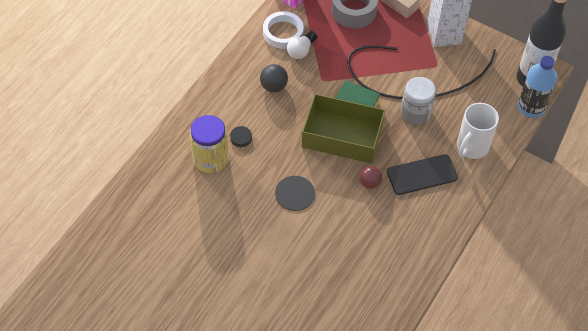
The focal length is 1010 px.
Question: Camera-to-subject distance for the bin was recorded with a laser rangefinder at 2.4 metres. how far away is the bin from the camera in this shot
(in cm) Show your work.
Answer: Depth = 240.0 cm, as given
There's nothing to calculate: the depth is 240.0 cm.
